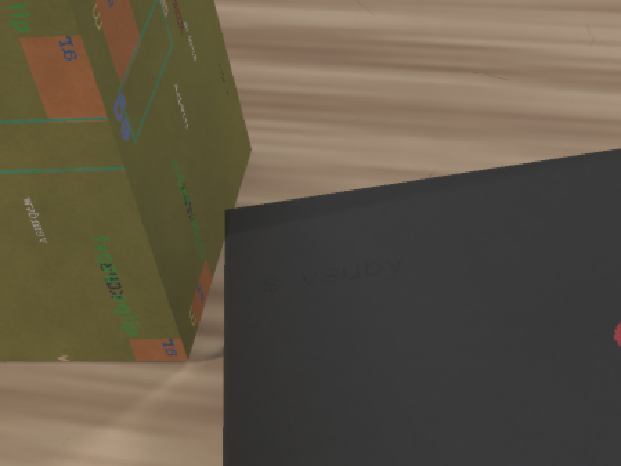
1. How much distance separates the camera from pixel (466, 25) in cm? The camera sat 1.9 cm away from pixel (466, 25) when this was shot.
That 1.9 cm doesn't fit this picture. I'd estimate 32.4 cm.
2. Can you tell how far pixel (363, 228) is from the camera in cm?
24.2 cm
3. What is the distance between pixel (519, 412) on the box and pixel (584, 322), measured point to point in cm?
1.9 cm
